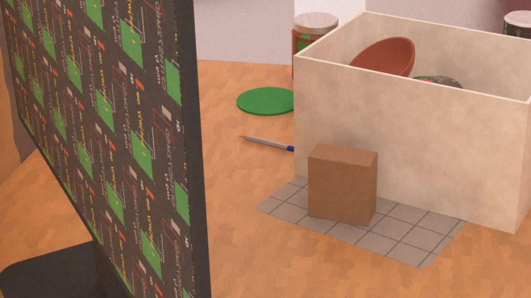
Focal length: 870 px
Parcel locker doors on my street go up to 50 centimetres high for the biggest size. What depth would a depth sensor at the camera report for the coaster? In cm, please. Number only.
135.6
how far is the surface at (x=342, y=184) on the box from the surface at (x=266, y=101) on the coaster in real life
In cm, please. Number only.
36.2
